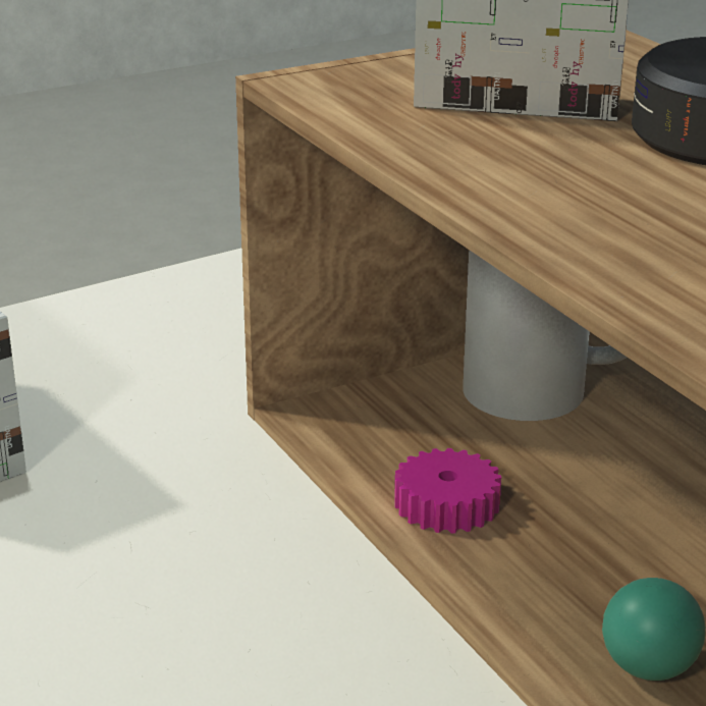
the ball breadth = 1.6 in
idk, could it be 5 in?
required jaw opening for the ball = 1.6 in
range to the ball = 24.4 in
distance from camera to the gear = 29.2 in
